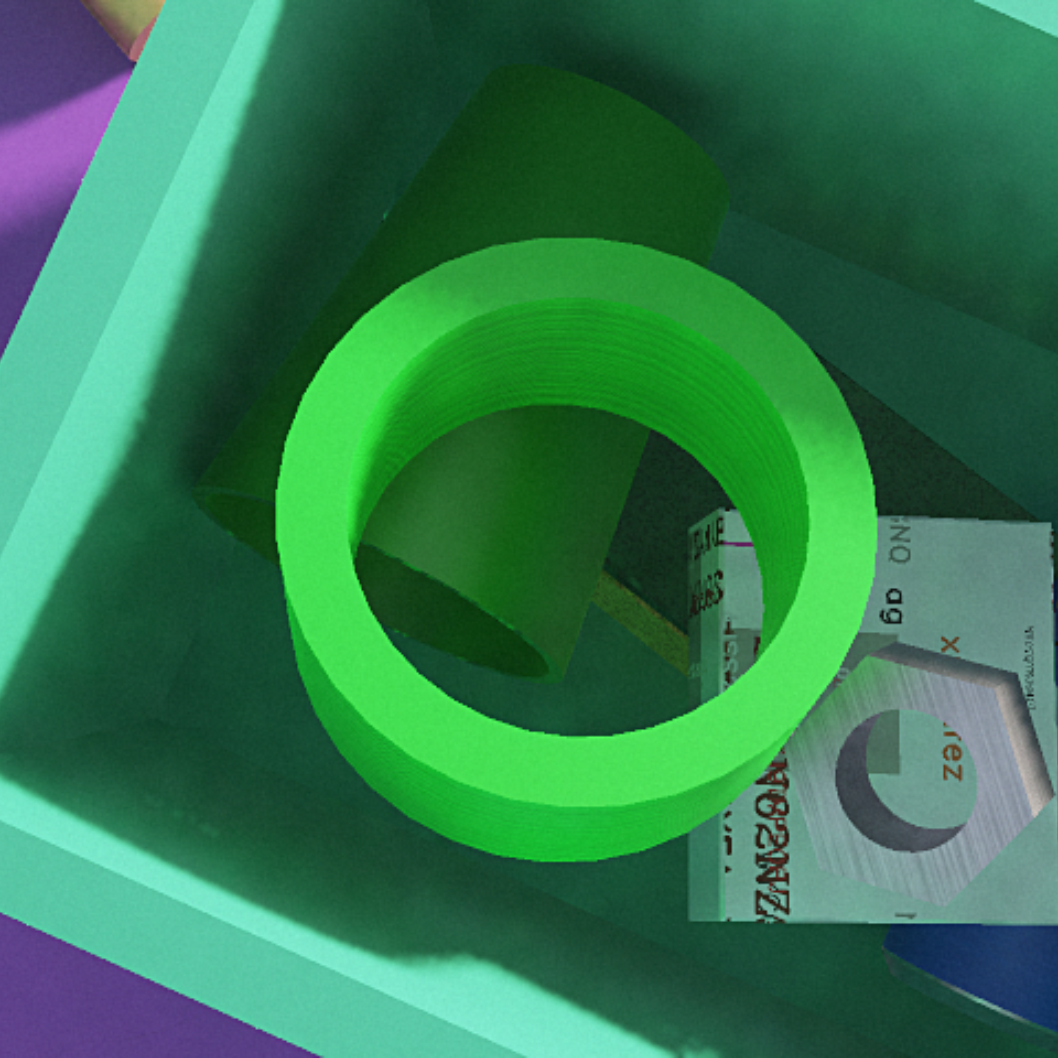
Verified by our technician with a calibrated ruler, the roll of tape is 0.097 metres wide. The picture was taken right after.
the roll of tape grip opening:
0.097 metres.
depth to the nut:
0.387 metres.
